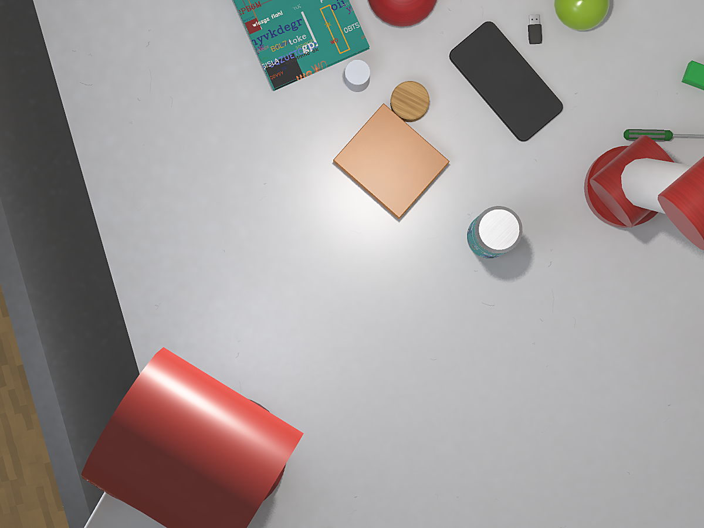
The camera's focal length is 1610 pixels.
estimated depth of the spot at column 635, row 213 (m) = 1.8
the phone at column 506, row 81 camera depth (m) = 1.9
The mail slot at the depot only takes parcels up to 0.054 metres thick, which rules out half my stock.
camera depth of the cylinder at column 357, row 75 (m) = 1.9
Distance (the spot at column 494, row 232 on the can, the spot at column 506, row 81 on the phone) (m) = 0.2
